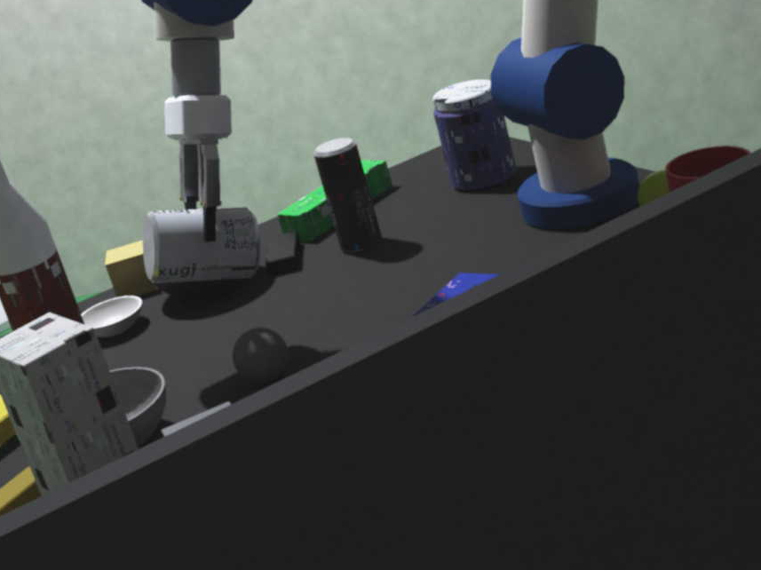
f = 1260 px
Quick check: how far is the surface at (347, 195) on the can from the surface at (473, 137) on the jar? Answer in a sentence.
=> They're about 0.2 m apart.
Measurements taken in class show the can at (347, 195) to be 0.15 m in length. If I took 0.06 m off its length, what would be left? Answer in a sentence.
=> It works out to 0.09 m.
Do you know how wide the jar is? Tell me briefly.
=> 0.09 m wide.
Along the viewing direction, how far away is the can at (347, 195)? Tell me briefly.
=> Depth: 1.6 m.
